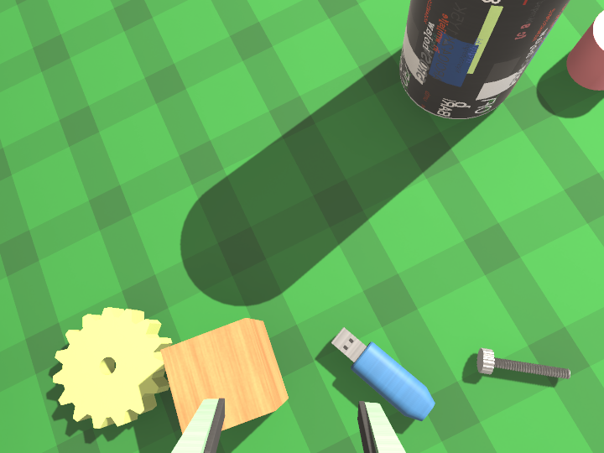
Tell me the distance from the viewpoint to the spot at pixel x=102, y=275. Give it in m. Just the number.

0.208

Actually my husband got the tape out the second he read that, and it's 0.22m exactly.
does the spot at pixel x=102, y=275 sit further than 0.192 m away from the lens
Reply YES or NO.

YES

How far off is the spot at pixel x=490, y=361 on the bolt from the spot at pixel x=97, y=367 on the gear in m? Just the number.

0.167

